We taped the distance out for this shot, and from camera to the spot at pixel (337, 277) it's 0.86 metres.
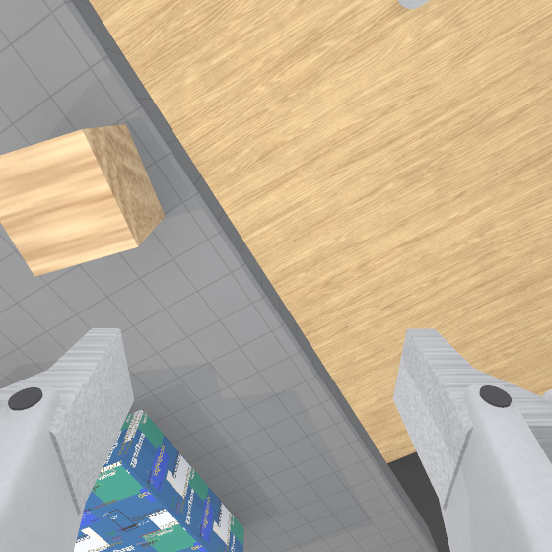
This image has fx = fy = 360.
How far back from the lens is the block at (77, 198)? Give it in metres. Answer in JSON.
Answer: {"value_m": 0.09}
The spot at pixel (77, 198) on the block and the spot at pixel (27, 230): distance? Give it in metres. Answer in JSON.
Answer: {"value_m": 0.017}
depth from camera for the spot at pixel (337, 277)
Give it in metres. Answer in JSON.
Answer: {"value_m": 0.86}
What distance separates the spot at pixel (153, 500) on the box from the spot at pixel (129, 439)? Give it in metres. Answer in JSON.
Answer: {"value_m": 0.027}
